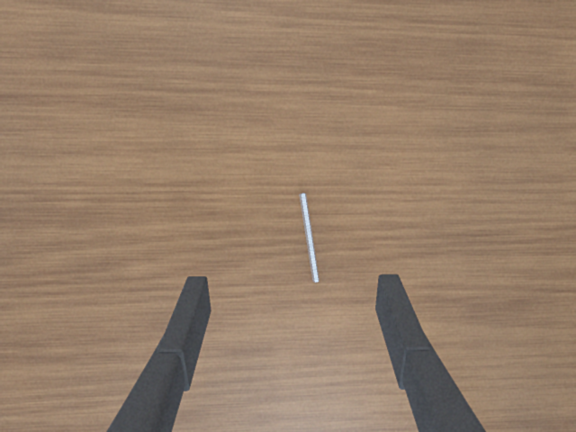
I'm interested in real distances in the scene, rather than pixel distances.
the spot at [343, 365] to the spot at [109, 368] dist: 173 mm
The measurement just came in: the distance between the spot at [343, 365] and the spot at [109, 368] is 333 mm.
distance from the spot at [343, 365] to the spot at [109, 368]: 333 mm
